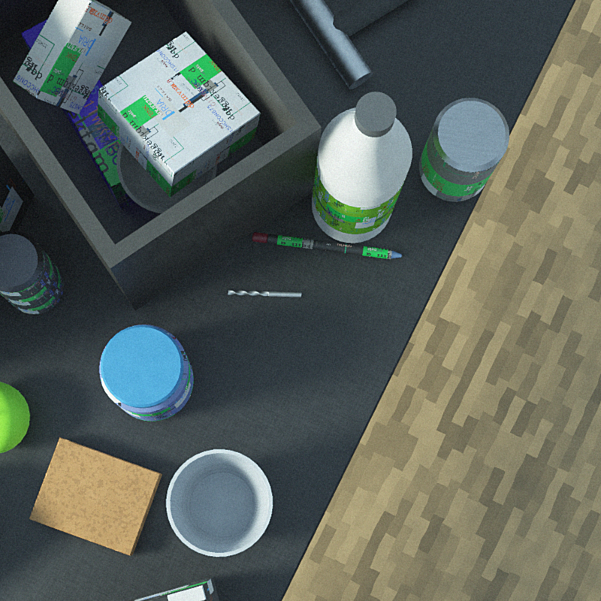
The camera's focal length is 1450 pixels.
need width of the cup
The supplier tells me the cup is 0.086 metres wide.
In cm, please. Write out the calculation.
Actual size ≈ 8.6 cm, as given
So the width is 8.6 cm.
